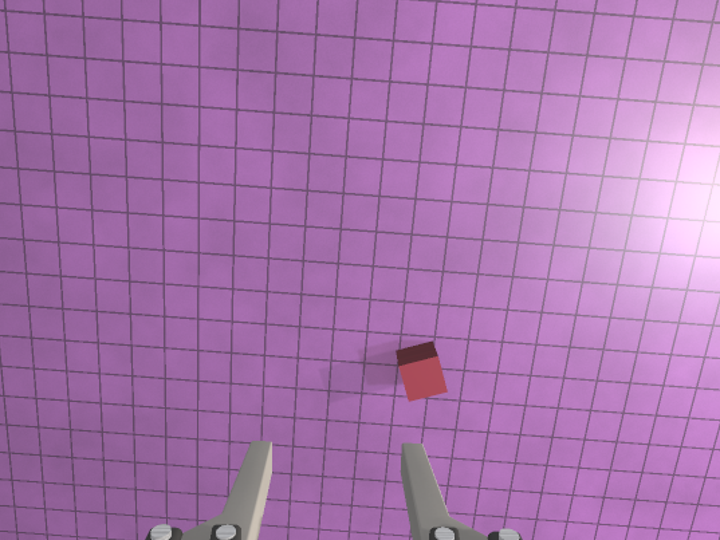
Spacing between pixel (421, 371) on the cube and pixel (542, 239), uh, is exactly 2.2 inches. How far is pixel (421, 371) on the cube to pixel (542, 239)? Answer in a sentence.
It's 2.2 inches.
